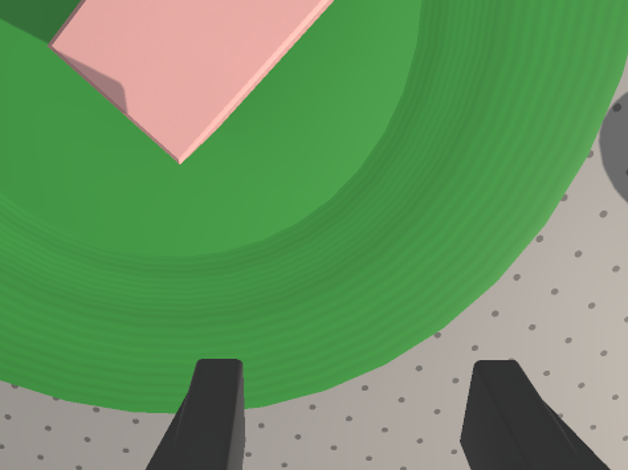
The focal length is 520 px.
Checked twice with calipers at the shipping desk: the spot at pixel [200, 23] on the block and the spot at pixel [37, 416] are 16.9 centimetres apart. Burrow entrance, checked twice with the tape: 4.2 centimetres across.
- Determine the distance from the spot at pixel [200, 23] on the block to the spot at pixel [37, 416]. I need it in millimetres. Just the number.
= 169
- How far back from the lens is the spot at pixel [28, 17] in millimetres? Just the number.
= 147
